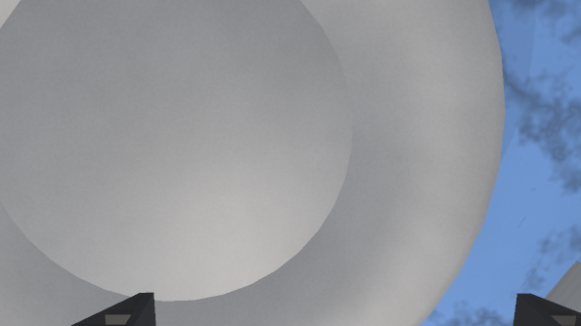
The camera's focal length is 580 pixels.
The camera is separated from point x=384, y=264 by 19 centimetres.
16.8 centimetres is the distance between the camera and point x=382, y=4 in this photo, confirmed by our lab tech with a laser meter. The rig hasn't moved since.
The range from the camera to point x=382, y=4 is 16.8 centimetres.
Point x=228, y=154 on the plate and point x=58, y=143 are 5.2 centimetres apart.
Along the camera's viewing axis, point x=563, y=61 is 18.9 centimetres out.
